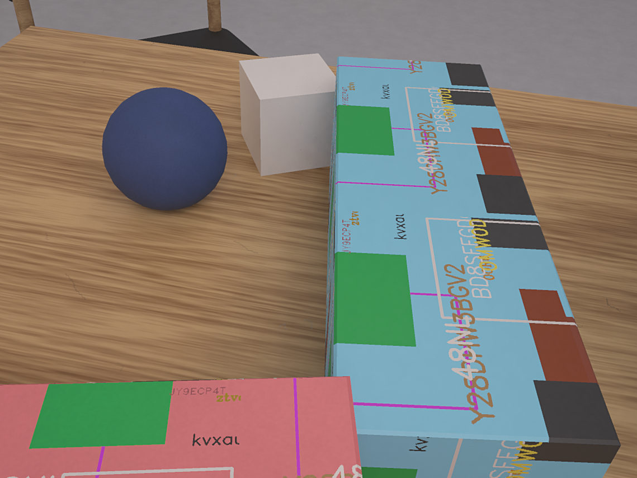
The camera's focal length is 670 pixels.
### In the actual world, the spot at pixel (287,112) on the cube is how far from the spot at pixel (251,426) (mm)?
240 millimetres

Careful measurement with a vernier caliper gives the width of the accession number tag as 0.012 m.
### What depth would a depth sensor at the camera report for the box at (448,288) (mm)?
192 millimetres

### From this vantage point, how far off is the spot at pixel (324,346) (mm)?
263 millimetres

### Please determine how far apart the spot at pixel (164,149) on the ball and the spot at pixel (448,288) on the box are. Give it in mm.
150 millimetres

